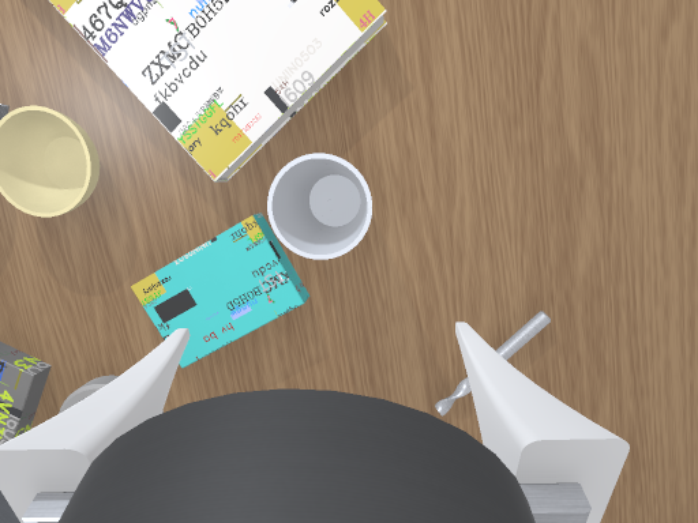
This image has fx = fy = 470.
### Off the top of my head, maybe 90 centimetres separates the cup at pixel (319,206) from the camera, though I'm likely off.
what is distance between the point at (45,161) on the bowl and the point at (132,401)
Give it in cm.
35.1 centimetres.

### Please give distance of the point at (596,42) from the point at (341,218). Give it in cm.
21.7 centimetres.

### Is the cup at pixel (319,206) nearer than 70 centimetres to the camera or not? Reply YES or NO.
YES.

